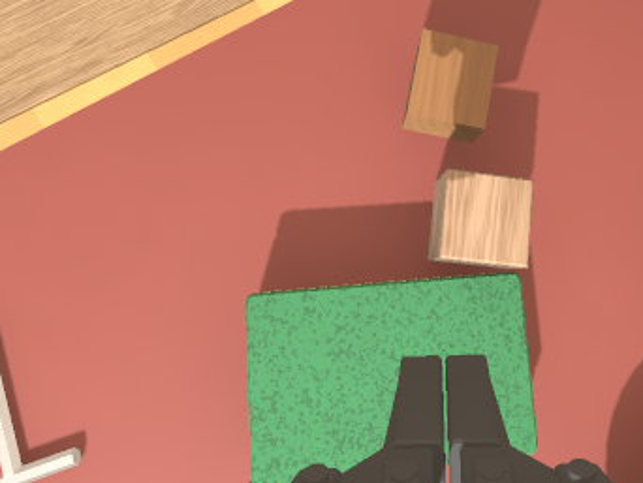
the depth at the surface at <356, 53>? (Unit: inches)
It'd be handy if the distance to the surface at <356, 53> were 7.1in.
9in.
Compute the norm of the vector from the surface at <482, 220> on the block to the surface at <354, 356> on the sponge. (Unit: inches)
2.6in.
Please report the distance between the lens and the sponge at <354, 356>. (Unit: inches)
7.7in.
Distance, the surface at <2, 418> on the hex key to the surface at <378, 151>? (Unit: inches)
6.5in.
